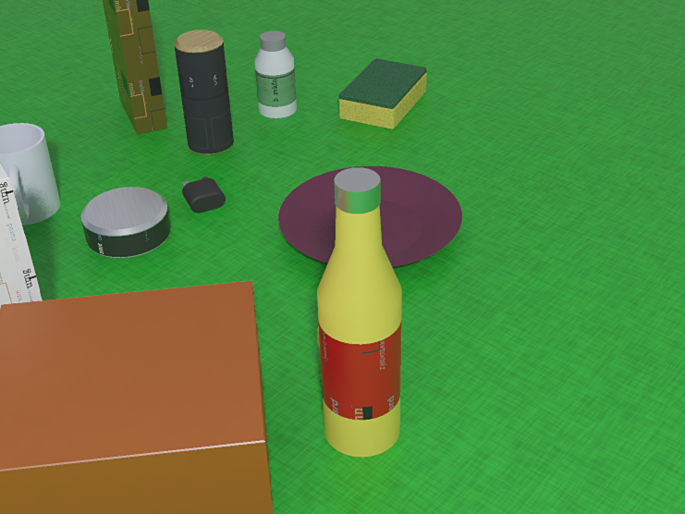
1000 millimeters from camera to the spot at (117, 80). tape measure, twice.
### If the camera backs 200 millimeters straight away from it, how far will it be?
That comes to 1200 millimeters.

